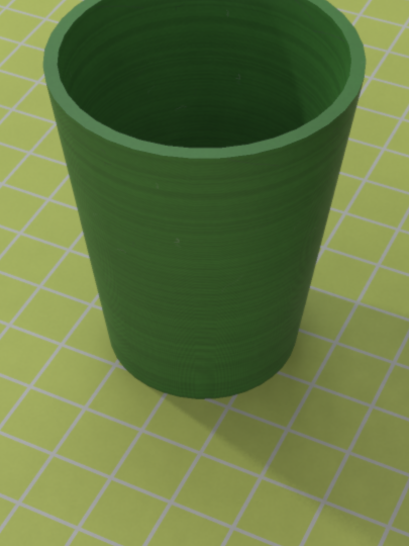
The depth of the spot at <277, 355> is 32.3 cm.
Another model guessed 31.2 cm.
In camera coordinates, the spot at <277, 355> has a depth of 32.3 cm.
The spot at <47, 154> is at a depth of 38.9 cm.
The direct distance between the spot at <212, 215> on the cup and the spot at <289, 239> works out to 2.3 cm.
